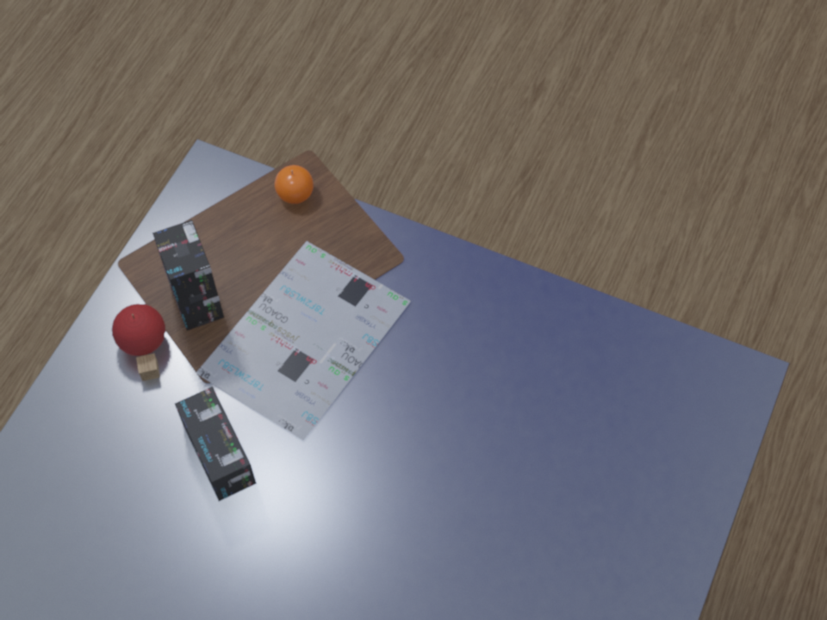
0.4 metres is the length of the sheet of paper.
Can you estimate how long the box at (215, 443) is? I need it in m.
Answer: 0.22
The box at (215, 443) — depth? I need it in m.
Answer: 2.59
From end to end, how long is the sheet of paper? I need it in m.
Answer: 0.4
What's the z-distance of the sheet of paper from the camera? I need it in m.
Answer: 2.82
